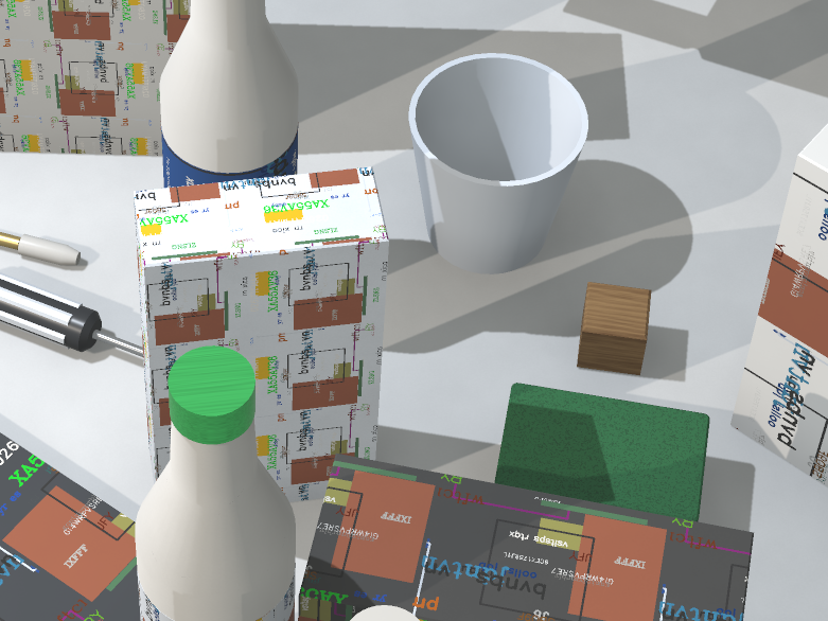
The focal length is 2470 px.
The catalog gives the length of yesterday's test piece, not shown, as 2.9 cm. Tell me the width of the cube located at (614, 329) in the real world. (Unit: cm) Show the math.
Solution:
Distance: about 112.7 cm
Edge pixels: (581, 324), (647, 332)
Apparent size = sqrt((647 - 581)^2 + (332 - 324)^2) = 66 px
True size = distance * apparent size / focal length = 112.7 * 66 / 2470 = 3.0 cm
